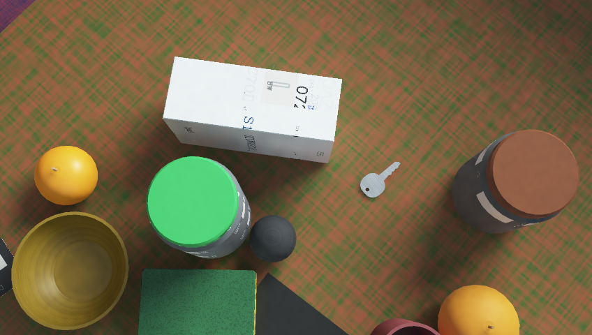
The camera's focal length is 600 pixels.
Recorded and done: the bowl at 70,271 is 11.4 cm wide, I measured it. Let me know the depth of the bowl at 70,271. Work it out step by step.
True size ≈ 11.4 cm (your figure)
Endpoints: (27, 313), (112, 228)
Size in pixels = √((112 − 27)² + (313 − 228)²) = 120 px
Depth = focal length × true size / size in pixels = 600 × 11.4 / 120 = 57.0 cm
